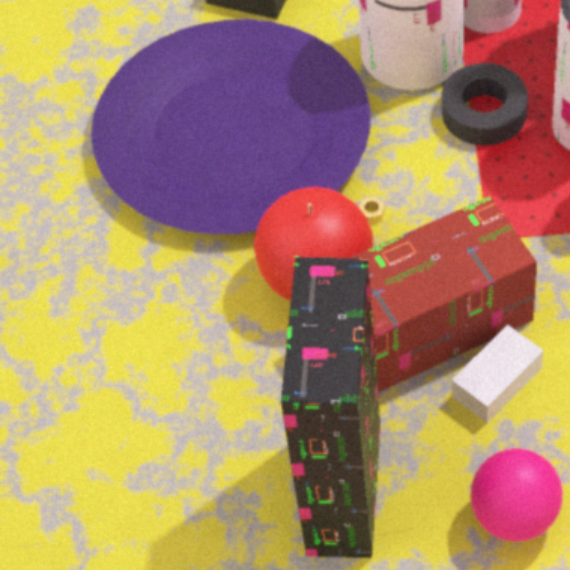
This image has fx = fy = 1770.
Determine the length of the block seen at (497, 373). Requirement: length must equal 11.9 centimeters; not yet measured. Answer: about 5.9 centimeters
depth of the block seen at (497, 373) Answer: about 112.7 centimeters
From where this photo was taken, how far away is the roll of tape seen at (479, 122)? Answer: about 124.7 centimeters
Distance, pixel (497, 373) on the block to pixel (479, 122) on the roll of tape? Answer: about 20.9 centimeters
